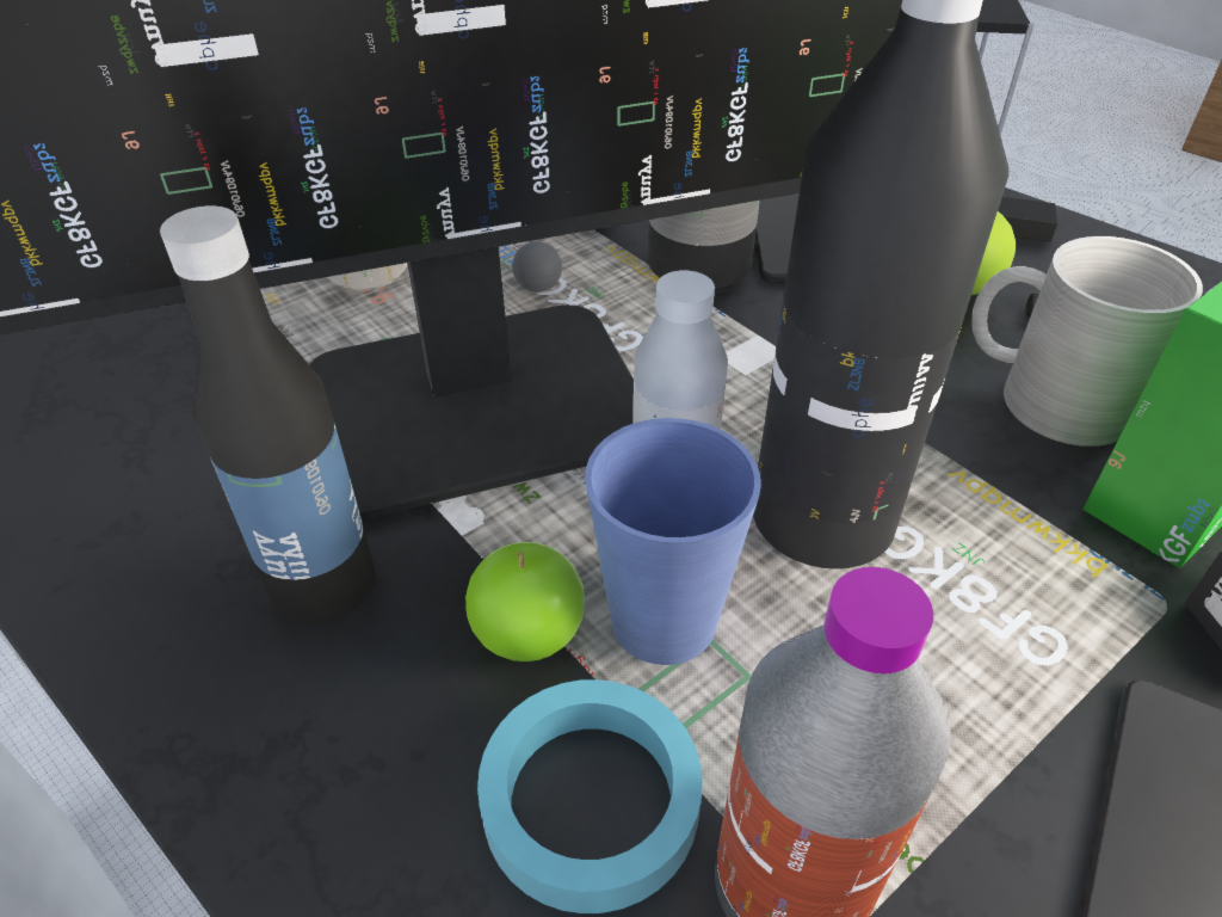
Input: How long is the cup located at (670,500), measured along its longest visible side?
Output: Probably 4.9in.
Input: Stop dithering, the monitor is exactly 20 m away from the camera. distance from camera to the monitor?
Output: I think there's been a mix-up: it looks like 20.4in, not 20 m.
